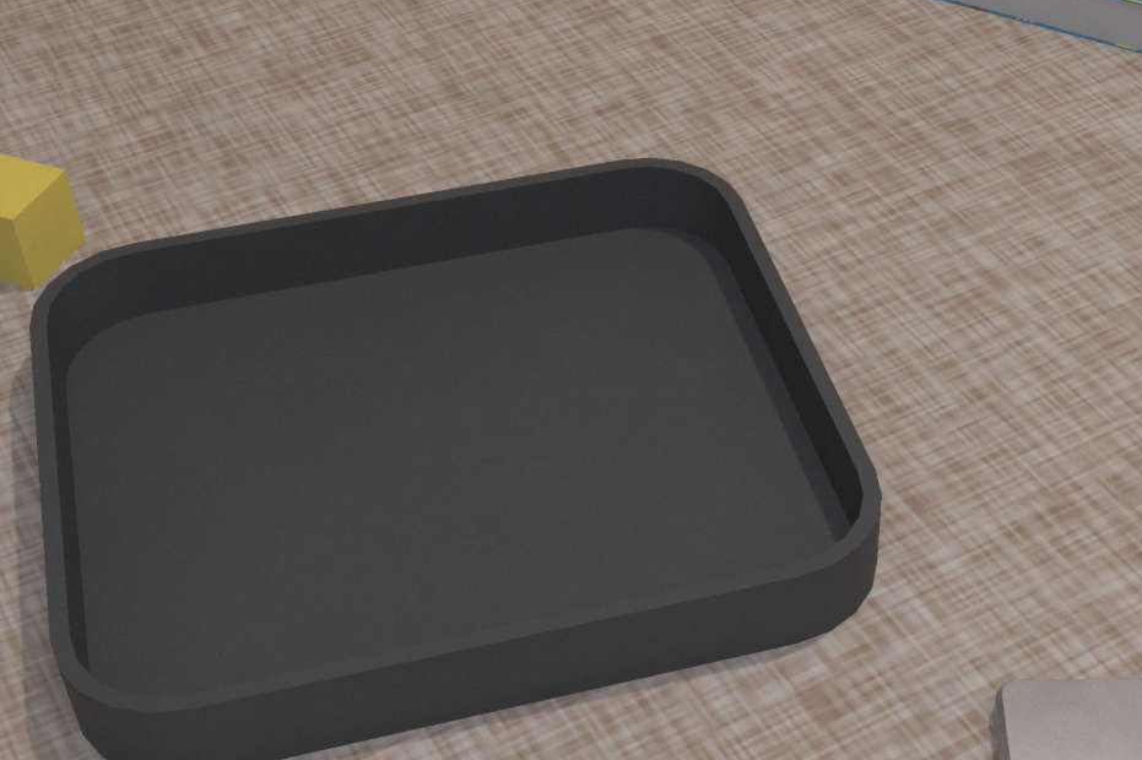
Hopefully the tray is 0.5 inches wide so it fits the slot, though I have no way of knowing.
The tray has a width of 11.5 inches.
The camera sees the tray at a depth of 30.5 inches.
